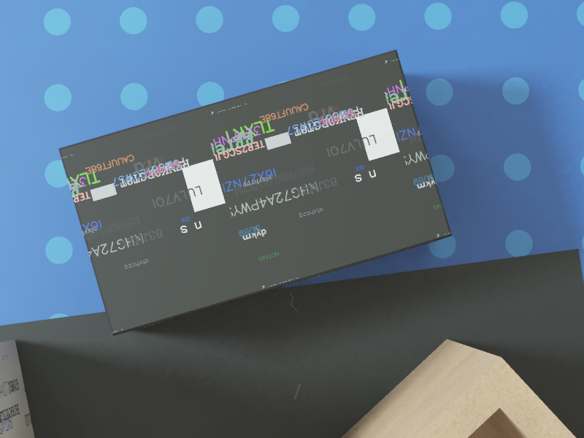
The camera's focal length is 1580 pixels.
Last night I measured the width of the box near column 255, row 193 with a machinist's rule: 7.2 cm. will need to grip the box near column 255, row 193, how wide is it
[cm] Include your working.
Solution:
Actual span = 7.2 cm, as given
No estimate is needed, so the answer is 7.2 cm.
